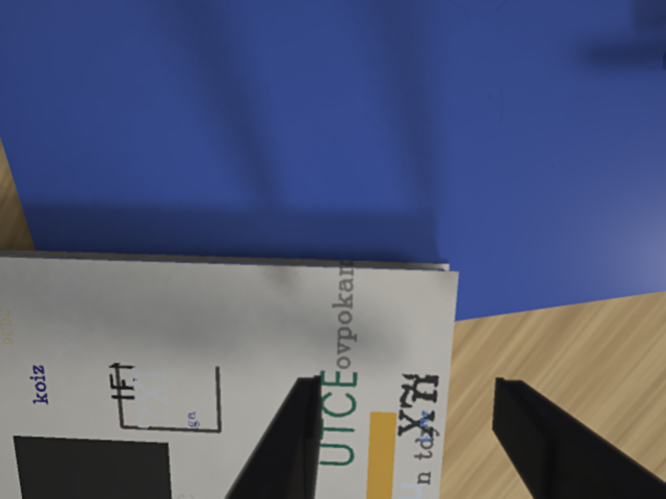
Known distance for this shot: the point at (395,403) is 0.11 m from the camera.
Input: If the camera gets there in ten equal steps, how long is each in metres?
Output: 0.011 m
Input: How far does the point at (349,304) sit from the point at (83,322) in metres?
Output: about 0.078 m
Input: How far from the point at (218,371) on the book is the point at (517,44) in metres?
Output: about 0.126 m
